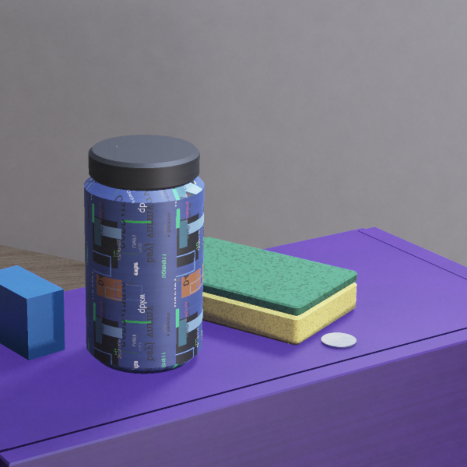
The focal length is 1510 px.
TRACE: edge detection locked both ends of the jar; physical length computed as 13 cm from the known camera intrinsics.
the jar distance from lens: 79 cm
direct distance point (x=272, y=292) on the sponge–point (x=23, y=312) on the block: 15 cm
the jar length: 13 cm
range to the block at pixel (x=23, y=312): 83 cm
